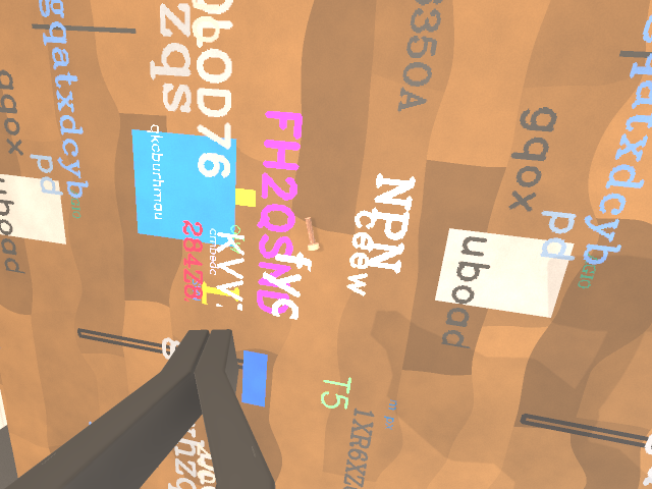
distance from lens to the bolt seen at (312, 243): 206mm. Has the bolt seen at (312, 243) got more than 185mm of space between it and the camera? yes
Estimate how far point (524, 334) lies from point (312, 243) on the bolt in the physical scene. 154mm
